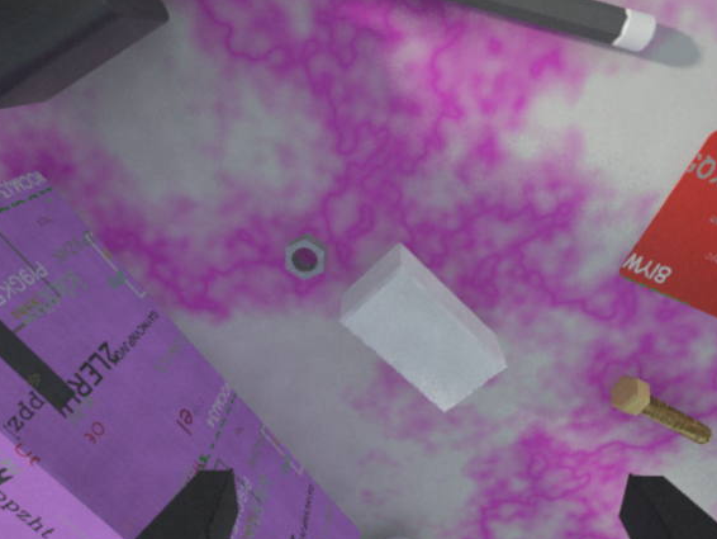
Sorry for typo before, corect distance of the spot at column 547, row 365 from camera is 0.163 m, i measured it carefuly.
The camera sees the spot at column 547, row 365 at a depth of 0.163 m.
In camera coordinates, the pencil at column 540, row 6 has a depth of 0.117 m.
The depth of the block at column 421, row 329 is 0.138 m.
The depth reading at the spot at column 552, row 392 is 0.167 m.
